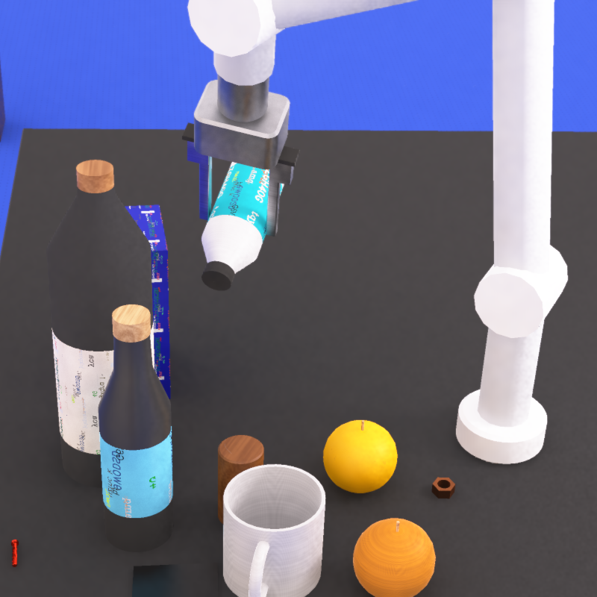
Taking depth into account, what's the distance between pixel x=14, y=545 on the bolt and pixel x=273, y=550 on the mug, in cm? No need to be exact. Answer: 24
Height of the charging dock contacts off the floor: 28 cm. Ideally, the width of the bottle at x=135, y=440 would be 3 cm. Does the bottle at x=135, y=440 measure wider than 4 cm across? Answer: Yes.
